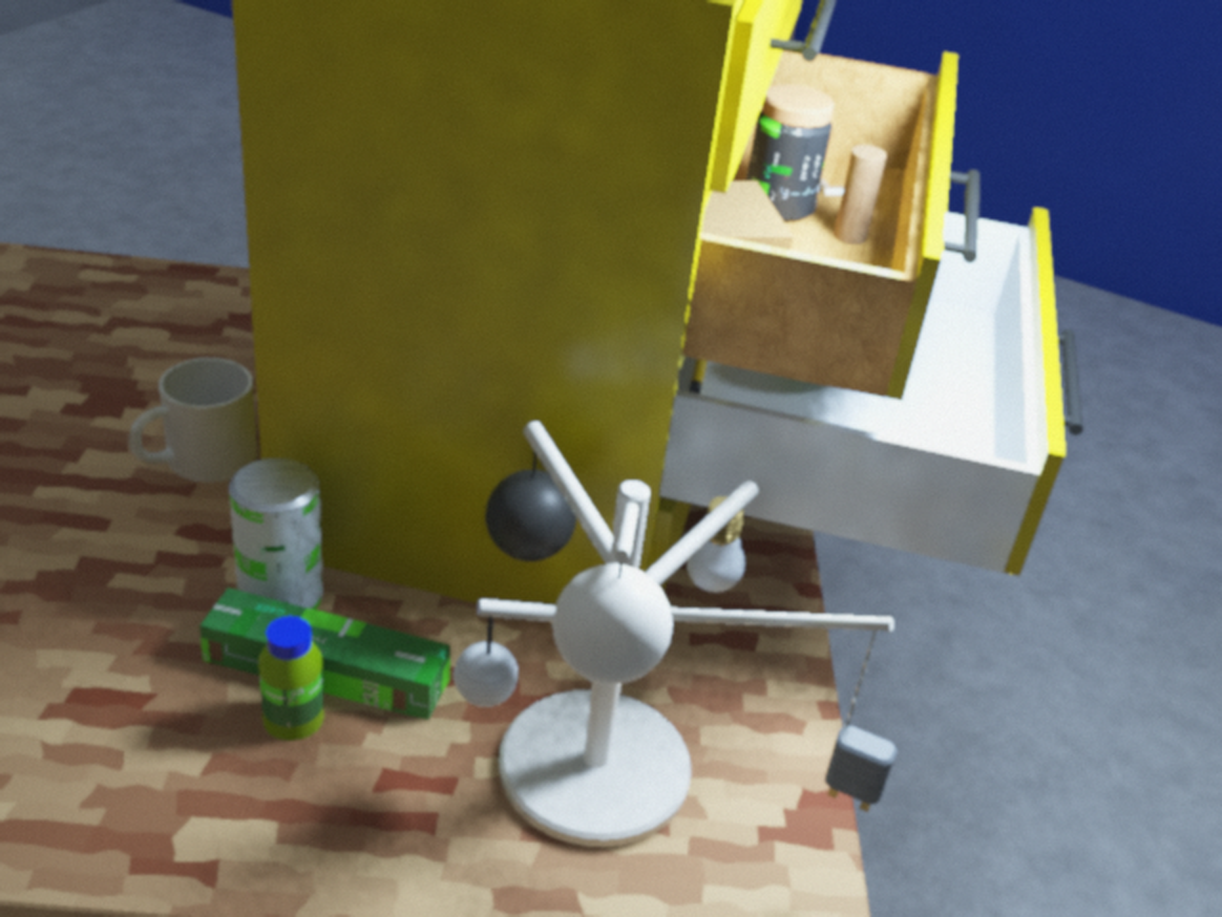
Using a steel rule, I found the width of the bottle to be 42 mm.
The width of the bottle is 42 mm.
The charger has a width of 36 mm.
